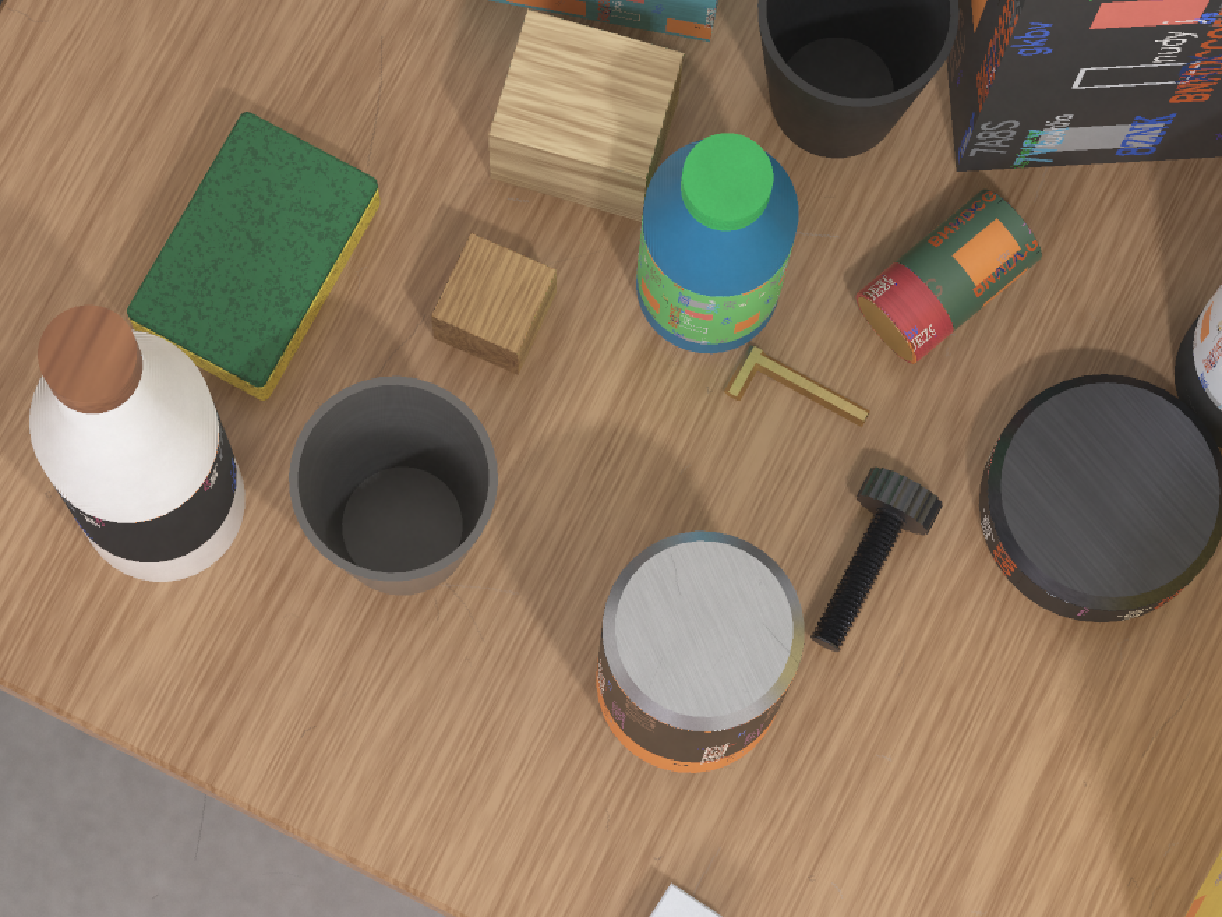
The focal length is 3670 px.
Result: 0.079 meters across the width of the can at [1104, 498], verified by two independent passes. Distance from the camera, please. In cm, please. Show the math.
Actual span = 7.9 cm (as stated)
Opposite edges: (1015, 585), (1190, 410)
Apparent span = √((1190 − 1015)² + (585 − 410)²) = 247 px
Depth = focal length × actual span / apparent span = 3670 × 7.9 / 247 = 117.4 cm
